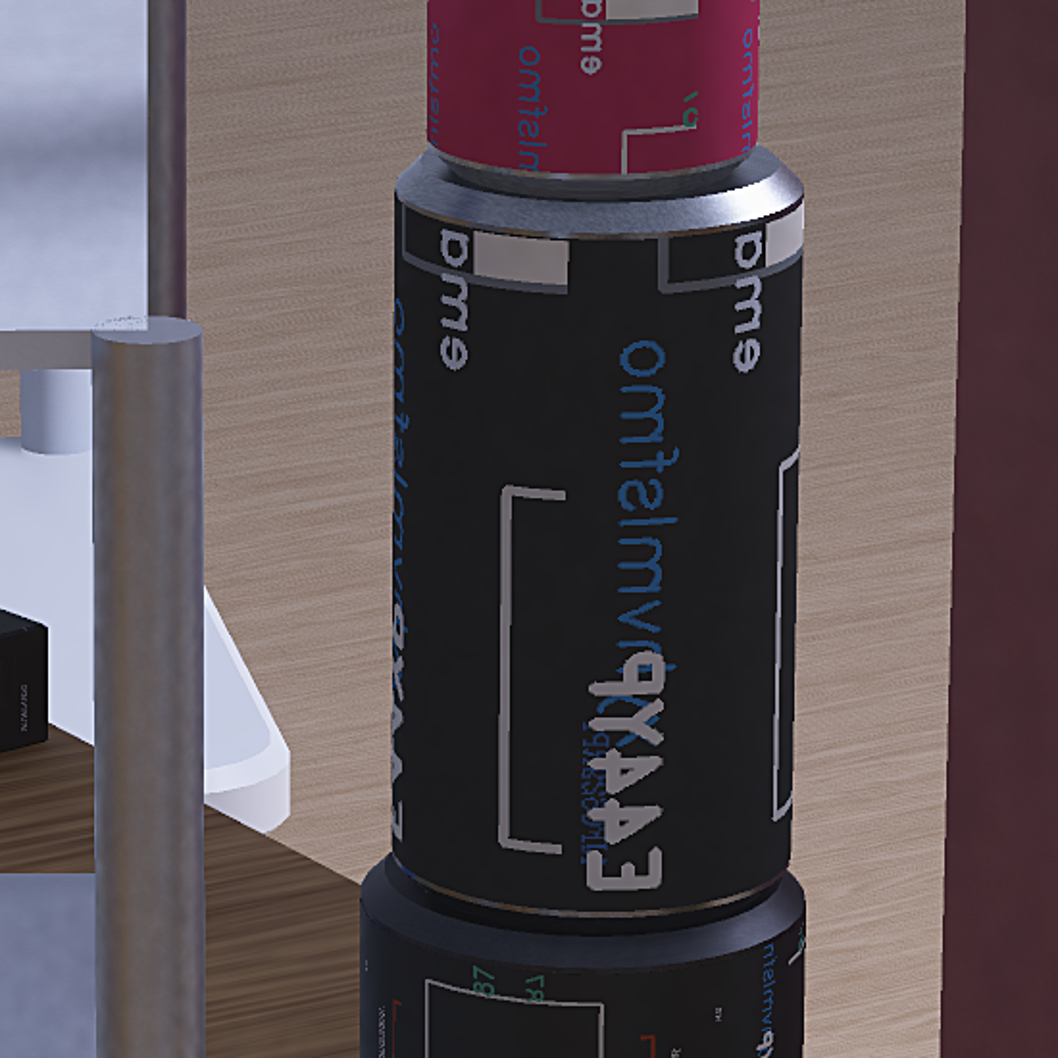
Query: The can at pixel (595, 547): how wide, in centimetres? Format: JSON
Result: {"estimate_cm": 6.5}
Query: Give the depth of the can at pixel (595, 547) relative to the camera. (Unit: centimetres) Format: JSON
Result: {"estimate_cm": 112.2}
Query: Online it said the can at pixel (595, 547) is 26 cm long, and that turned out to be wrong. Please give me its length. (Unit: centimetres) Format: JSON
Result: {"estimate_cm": 12.1}
